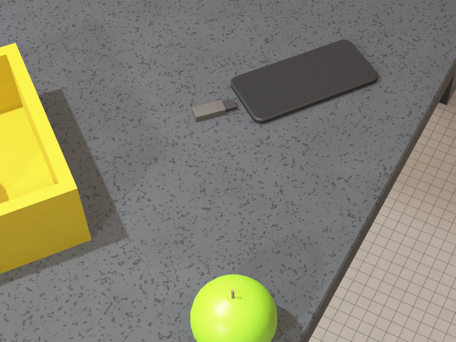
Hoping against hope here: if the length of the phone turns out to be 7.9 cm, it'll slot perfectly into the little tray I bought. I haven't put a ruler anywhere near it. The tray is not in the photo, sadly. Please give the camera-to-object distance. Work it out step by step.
Real span ≈ 14.5 cm
Opposite edges: (241, 102), (366, 59)
Span in the image = sqrt((366 - 241)^2 + (102 - 59)^2) = 132 px
Focal length ≈ 810 px
Distance = focal length * real span / span in the image = 810 * 14.5 / 132 = 89.0 cm
